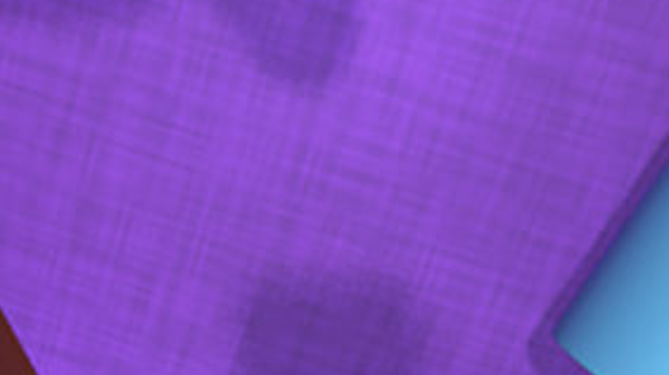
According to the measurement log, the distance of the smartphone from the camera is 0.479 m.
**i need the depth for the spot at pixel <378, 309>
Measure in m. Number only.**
0.142

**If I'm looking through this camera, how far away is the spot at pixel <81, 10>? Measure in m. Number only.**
0.136

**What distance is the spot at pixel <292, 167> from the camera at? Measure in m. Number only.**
0.139

